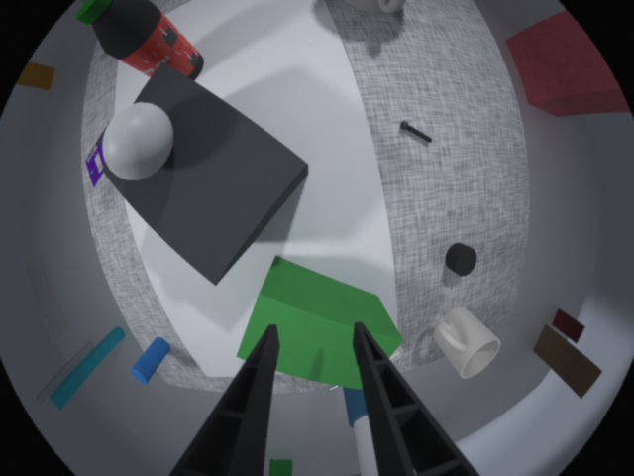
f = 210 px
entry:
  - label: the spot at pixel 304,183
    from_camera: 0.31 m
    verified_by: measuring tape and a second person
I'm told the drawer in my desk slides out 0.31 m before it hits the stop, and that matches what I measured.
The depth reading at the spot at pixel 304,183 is 0.31 m.
